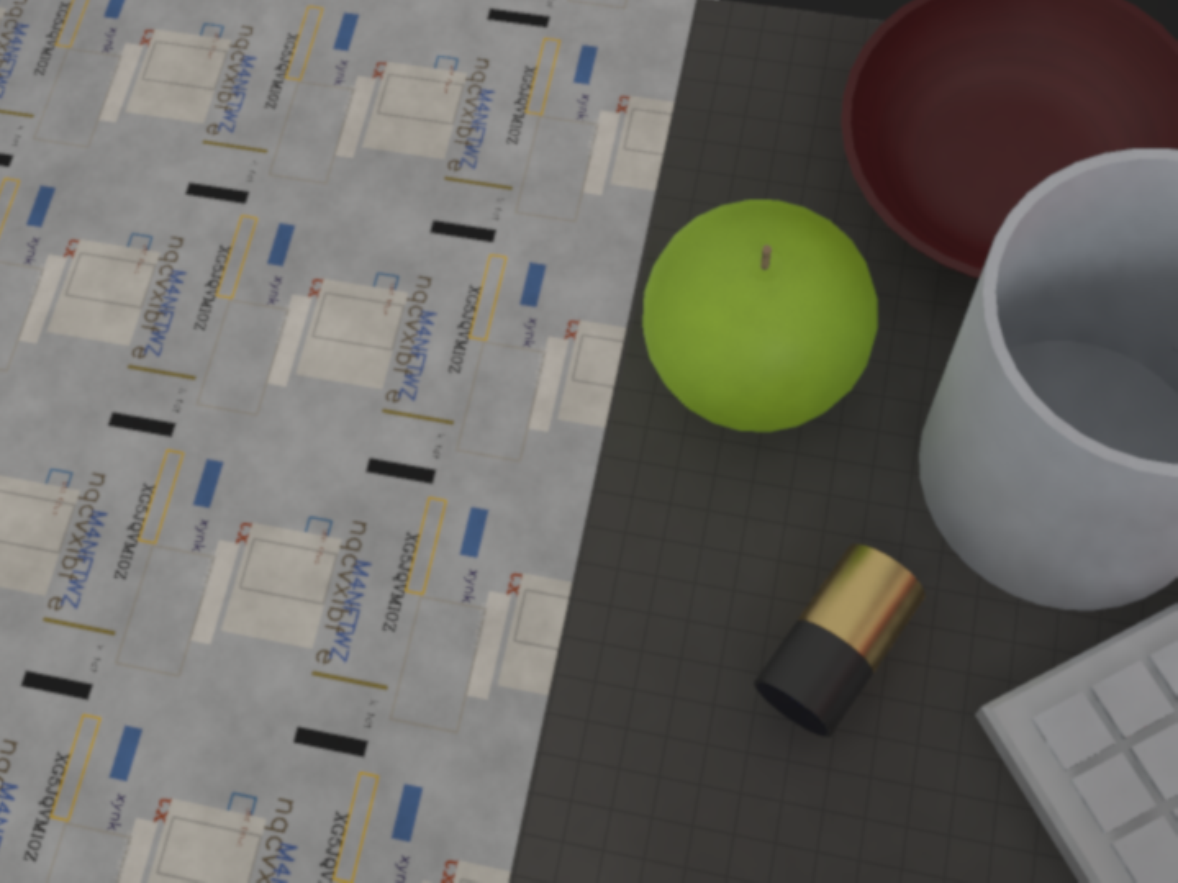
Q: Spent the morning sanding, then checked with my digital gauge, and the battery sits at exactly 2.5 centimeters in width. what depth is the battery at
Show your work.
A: Physical span = 2.5 cm (as stated)
Edges: (802, 613), (878, 664)
Span in the image = √((878 − 802)² + (664 − 613)²) = 92 px
Focal length ≈ 1670 px
Distance = focal length × physical span / span in the image = 1670 × 2.5 / 92 = 45.4 cm
